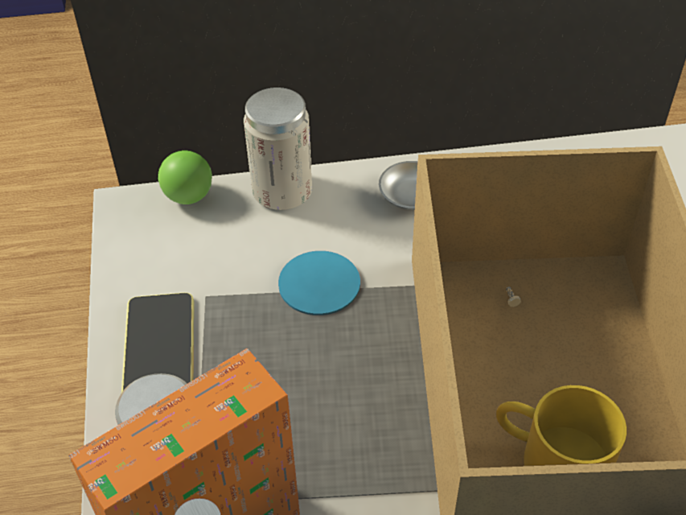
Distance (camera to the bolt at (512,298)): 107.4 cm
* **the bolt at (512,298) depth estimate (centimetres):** 107.4
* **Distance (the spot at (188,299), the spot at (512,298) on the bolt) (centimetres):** 37
